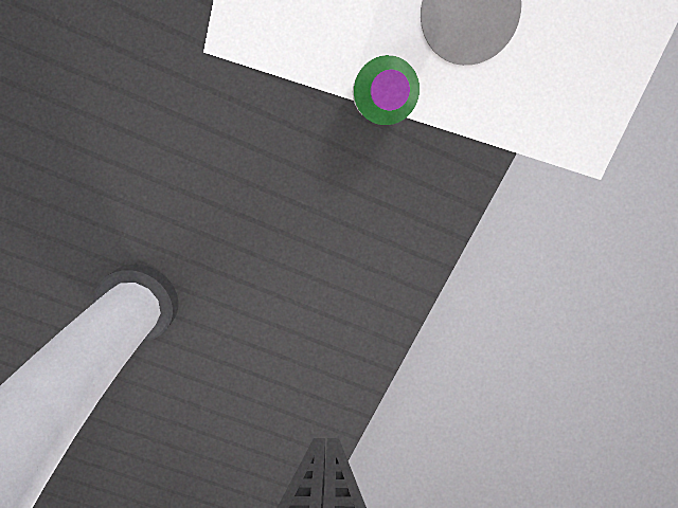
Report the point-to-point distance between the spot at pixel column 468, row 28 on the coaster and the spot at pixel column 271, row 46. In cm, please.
19.2 centimeters.

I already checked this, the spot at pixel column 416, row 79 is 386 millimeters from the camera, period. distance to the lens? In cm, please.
38.6 centimeters.

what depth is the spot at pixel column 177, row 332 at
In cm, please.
56.3 centimeters.

